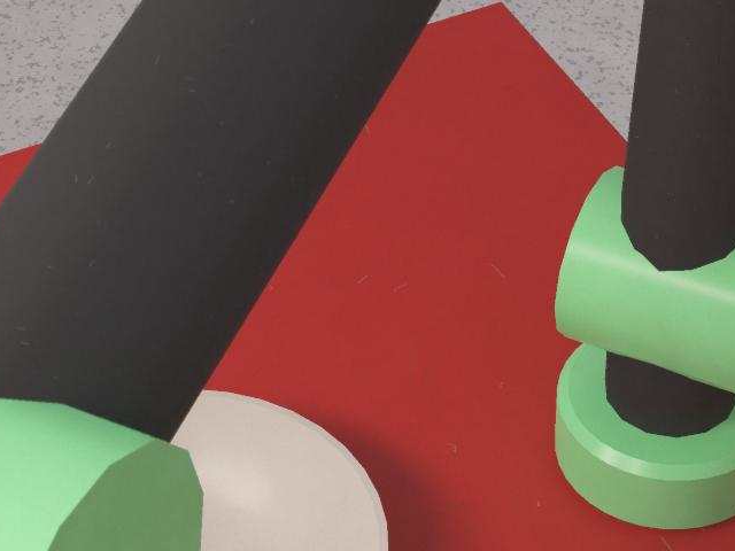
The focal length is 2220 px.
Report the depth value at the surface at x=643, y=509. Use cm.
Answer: about 82.2 centimetres
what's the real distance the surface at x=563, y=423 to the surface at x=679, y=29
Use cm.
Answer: about 18.1 centimetres
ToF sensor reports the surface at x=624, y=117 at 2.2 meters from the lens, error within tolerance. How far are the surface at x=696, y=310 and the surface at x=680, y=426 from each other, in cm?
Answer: about 6.7 centimetres
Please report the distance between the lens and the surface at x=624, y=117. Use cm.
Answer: 220 centimetres
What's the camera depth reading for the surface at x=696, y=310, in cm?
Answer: about 77 centimetres
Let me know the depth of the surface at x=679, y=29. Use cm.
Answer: about 72 centimetres
